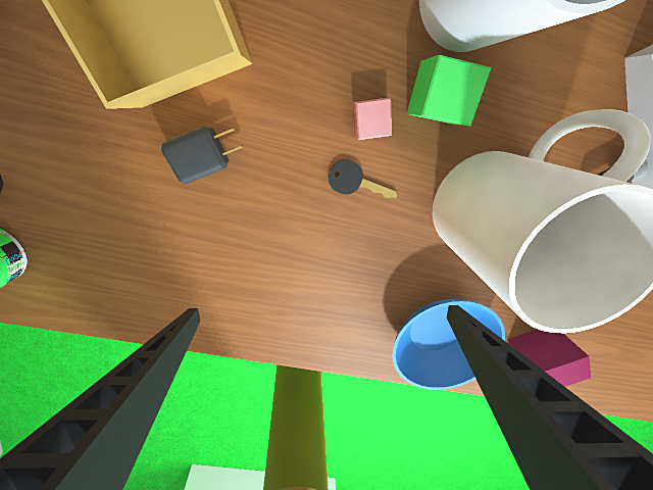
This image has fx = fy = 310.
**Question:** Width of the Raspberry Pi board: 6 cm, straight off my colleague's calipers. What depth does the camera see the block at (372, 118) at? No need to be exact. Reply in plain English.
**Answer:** Roughly 22 cm from the viewpoint.

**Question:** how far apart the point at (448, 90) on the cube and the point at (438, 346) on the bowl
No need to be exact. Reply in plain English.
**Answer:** Roughly 25 cm in a straight line.

